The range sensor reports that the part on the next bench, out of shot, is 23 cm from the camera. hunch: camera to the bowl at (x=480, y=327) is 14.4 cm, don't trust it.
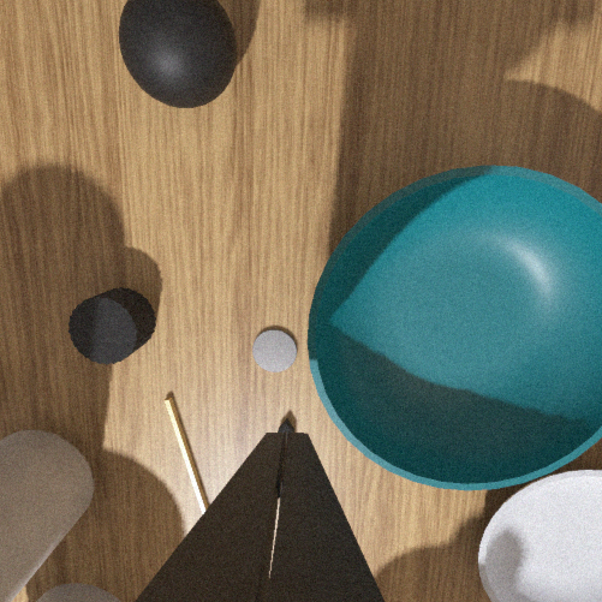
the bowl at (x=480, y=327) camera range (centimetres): 19.1
